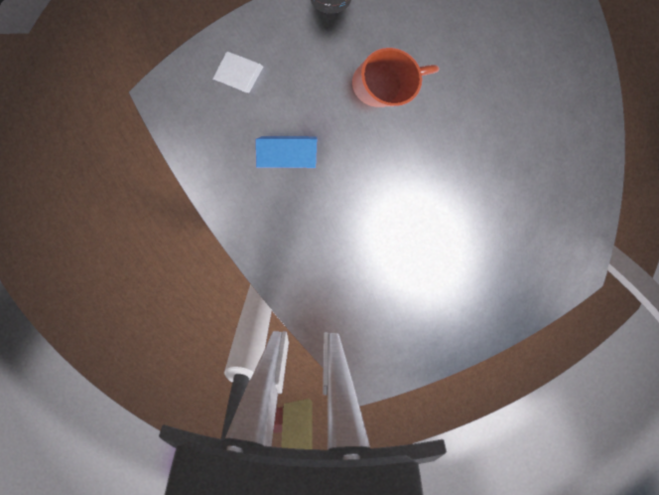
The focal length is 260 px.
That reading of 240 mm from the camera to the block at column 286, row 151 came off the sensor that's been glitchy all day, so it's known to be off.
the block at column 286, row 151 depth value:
302 mm
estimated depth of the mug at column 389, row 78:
283 mm
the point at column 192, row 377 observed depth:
1932 mm
